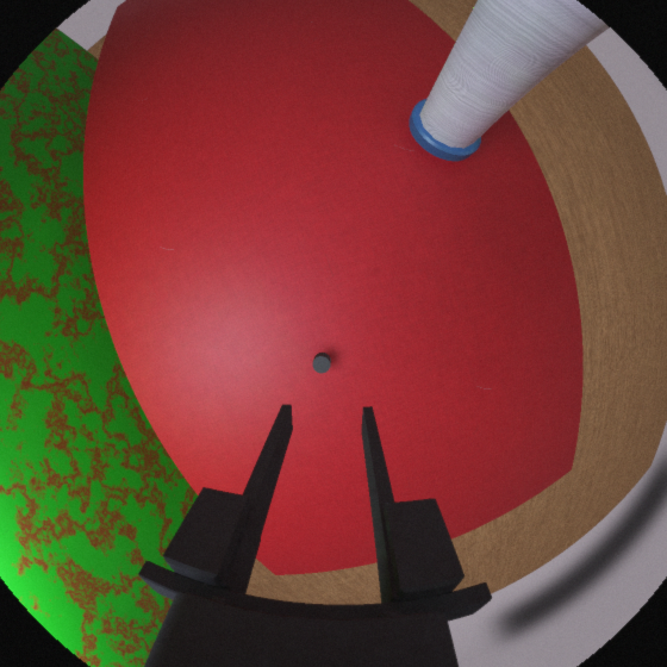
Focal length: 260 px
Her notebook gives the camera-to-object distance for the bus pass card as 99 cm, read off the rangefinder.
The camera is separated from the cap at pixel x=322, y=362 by 26.2 cm.
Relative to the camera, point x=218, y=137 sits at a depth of 23.1 cm.
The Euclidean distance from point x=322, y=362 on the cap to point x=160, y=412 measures 25.3 cm.
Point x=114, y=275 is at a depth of 26.3 cm.
